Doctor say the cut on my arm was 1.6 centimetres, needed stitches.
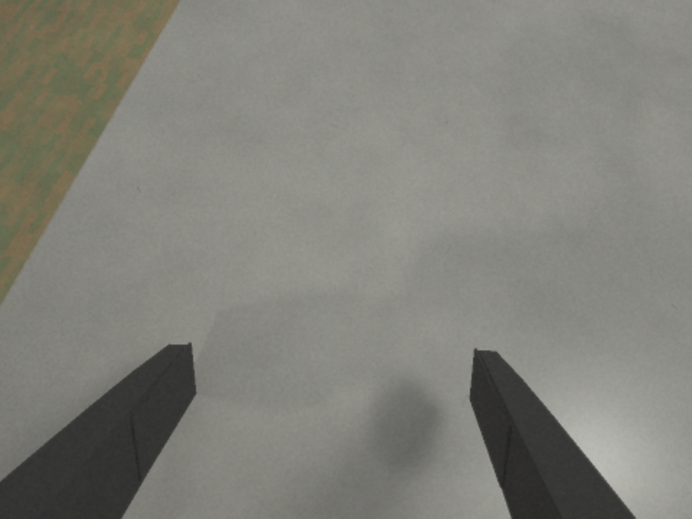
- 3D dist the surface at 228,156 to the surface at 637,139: 16.5 centimetres
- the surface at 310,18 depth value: 20.7 centimetres
